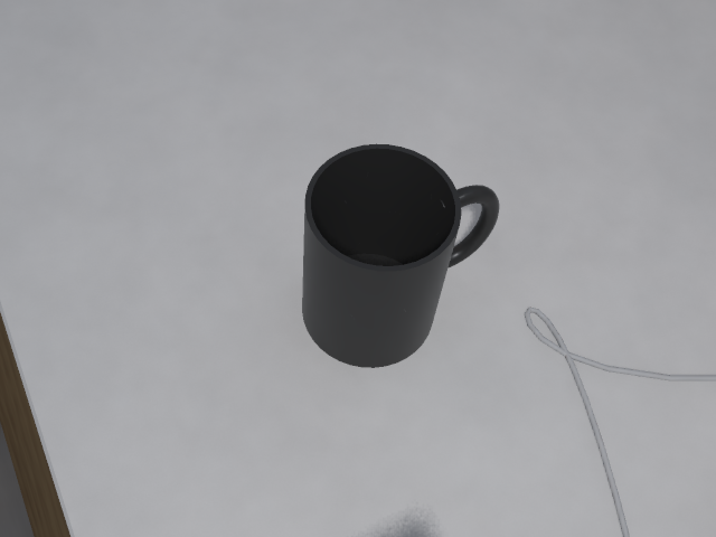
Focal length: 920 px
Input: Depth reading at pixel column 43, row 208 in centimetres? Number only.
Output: 57.3
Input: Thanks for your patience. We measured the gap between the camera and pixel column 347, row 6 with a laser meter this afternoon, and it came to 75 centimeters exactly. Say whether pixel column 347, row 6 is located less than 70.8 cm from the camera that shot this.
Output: no
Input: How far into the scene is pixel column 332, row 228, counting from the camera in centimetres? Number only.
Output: 57.6
